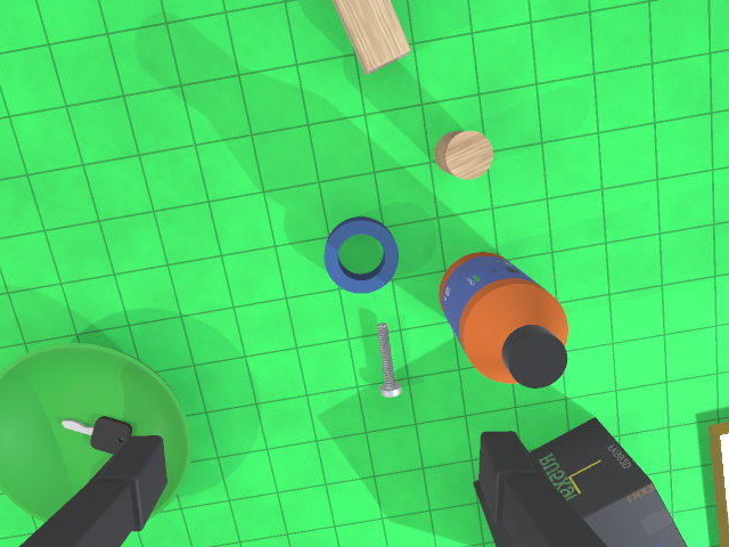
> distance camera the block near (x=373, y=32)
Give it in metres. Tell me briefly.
0.342 m, roughly.
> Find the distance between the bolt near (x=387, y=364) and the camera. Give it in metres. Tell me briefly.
Roughly 0.411 m from the viewpoint.
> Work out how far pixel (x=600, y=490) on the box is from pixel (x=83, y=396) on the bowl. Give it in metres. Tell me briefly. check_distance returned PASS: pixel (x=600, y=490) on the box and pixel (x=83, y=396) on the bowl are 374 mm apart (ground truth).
Based on your figure, 0.374 m.
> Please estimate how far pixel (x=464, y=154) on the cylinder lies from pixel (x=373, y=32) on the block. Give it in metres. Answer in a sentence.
It comes to 0.093 m.
